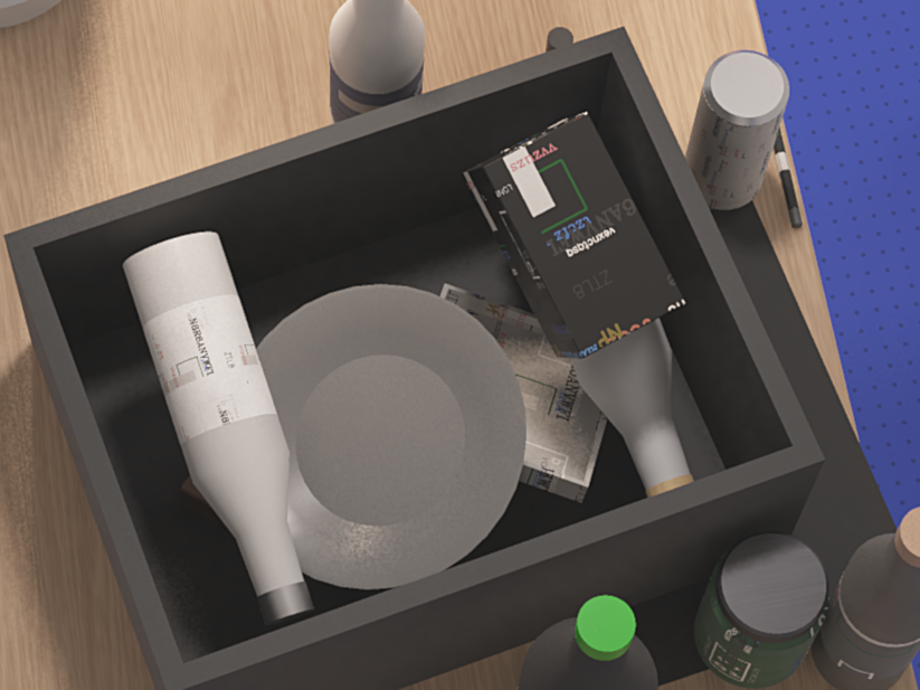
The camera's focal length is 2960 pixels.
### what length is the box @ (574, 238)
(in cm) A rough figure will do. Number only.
13

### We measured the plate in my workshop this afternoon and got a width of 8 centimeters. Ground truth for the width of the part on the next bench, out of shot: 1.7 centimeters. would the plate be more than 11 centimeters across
no

